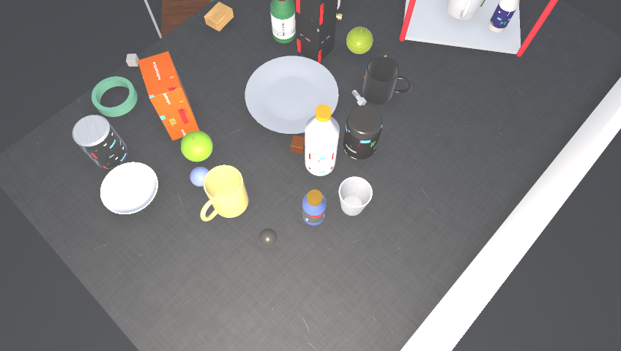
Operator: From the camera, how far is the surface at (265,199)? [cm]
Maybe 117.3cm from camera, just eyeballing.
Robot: The range from the camera to the surface at (265,199) is 97.3cm.
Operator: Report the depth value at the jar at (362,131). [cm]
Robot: Measured from the camera, the jar at (362,131) is 91.2cm away.
